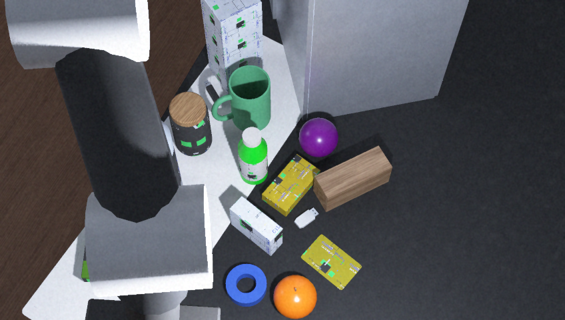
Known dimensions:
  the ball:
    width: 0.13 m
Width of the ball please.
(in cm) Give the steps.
Real size ≈ 13.0 cm (as stated)
So the width is 13.0 cm.
